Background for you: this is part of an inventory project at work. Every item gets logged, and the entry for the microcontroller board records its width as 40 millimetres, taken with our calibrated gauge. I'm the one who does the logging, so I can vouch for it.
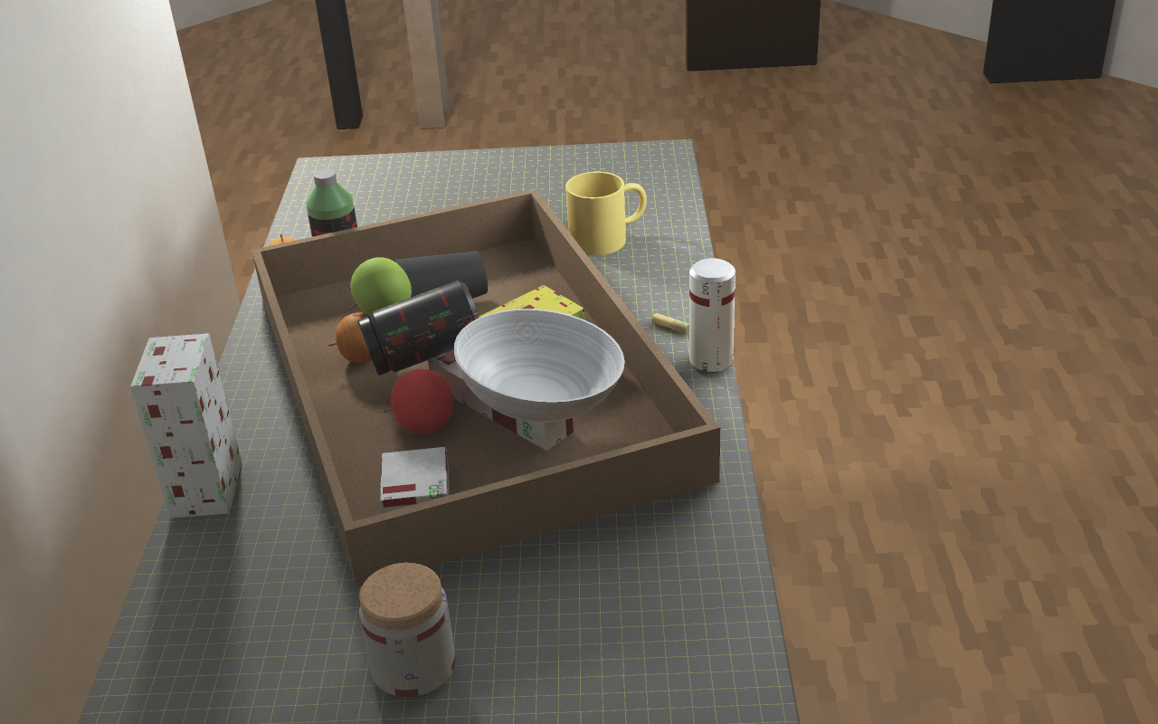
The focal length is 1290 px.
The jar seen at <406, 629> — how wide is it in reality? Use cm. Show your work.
Distance ≈ 114.0 cm
Opposite edges: (363, 636), (450, 622)
Size in the image = √((450 − 363)² + (636 − 622)²) = 88 px
True size = distance × size in the image / focal length = 114.0 × 88 / 1290 = 7.8 cm
